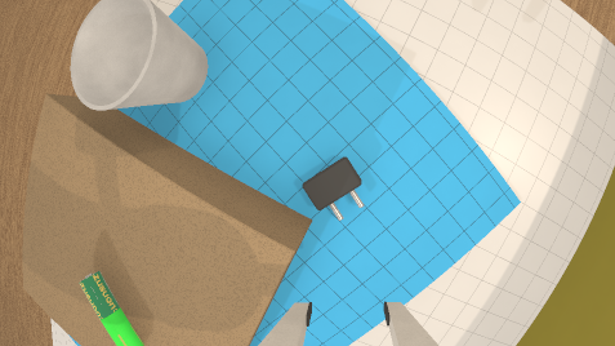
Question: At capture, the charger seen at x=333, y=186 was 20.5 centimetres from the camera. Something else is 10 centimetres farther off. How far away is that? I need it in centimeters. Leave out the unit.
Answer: 30.5

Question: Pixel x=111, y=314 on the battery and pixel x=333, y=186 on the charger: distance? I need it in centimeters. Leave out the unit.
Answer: 17.3

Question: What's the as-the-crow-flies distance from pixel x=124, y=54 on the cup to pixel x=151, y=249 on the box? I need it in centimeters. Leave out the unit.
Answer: 13.4

